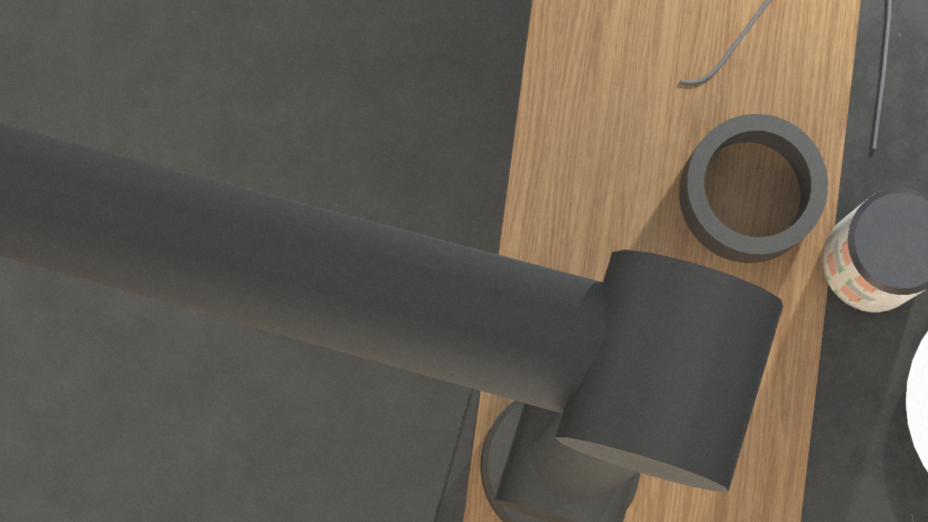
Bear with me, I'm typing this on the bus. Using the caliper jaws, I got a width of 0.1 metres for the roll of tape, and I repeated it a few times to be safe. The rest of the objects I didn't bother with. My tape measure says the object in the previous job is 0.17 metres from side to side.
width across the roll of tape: 0.1 metres
